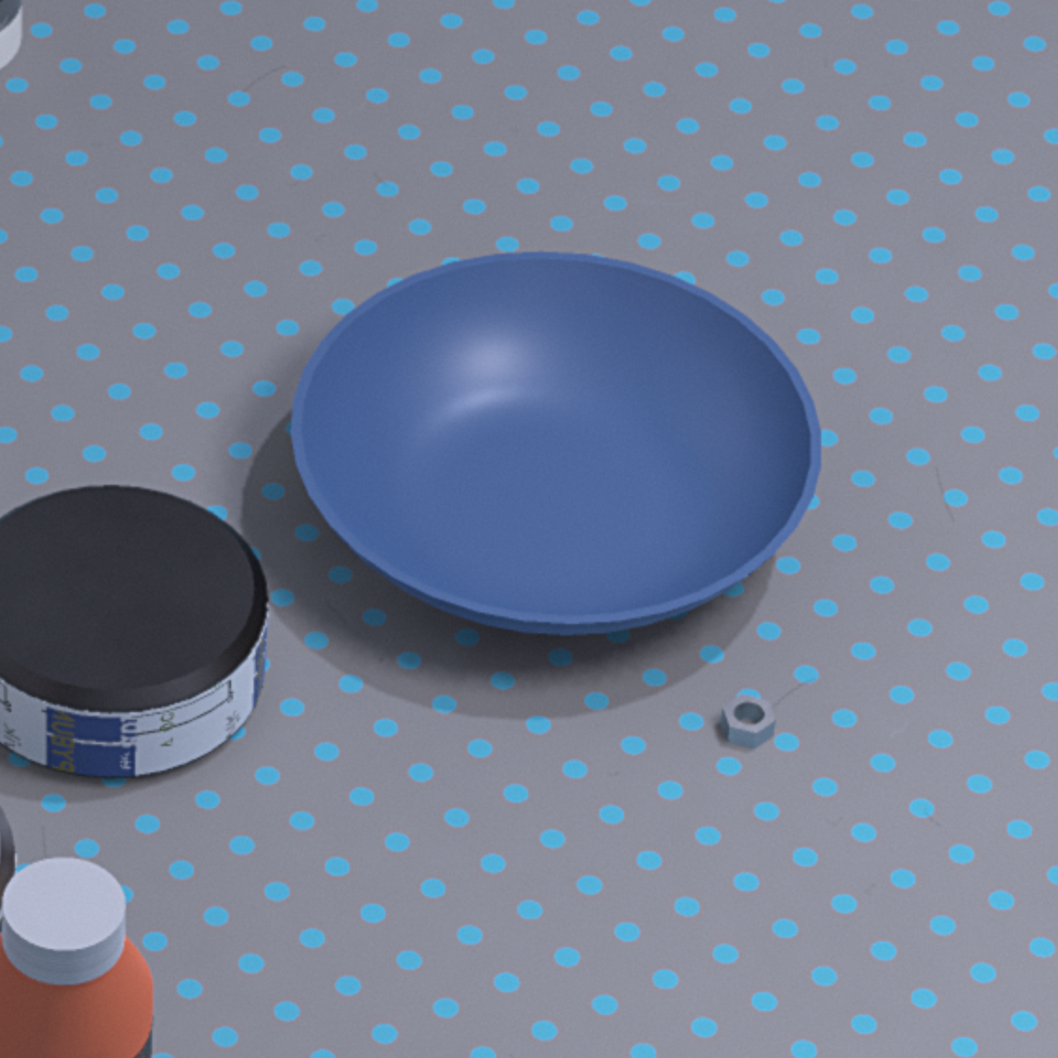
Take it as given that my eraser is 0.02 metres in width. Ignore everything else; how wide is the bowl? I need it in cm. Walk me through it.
Depth: about 171.5 cm
Opposite edges: (294, 443), (820, 443)
Size in the image = 820 - 294 = 526 px
Focal length: about 6180 px
Actual size = depth * size in the image / focal length = 171.5 * 526 / 6180 = 14.6 cm
